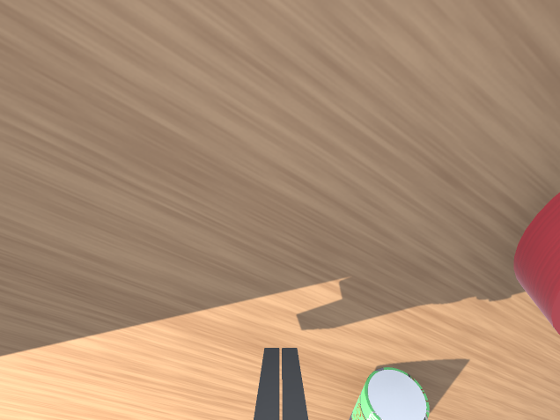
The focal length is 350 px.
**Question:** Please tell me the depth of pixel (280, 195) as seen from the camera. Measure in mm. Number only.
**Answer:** 95

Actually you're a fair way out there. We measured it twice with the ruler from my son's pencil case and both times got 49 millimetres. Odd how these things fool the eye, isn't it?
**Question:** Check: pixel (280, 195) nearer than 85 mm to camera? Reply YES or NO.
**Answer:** YES.

